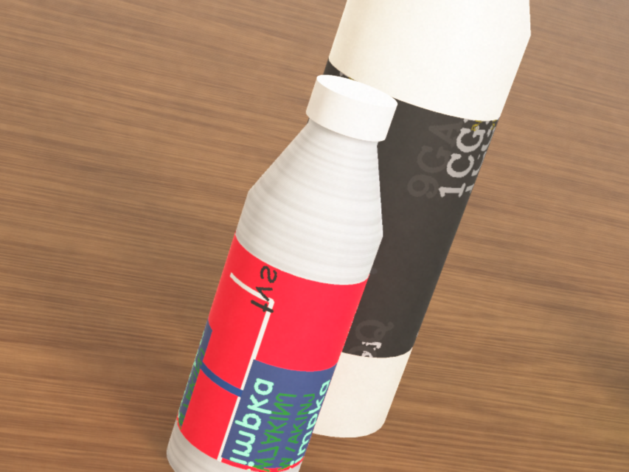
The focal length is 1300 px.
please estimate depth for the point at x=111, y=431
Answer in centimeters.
around 50.7 centimetres

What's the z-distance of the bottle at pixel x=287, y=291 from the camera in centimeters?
around 45.8 centimetres

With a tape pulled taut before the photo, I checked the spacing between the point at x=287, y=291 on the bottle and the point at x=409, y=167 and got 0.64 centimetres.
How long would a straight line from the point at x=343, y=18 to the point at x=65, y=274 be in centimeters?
around 19.7 centimetres

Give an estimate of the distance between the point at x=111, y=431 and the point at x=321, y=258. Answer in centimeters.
around 11.9 centimetres

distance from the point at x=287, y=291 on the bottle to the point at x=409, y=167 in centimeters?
I think there's been a mix-up: it looks like 9 centimetres, not 0.64 centimetres.

